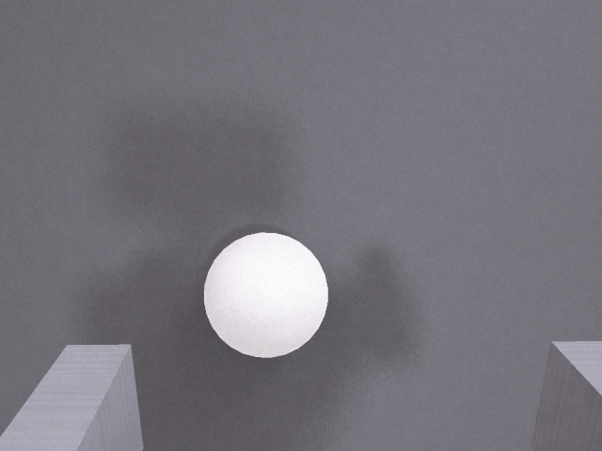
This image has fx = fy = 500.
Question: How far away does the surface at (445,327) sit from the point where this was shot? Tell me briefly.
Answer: Somewhere near 19.6 centimeters.

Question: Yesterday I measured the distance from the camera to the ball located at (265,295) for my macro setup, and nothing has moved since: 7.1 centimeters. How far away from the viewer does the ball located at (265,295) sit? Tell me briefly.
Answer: The answer is 7.1 centimeters.

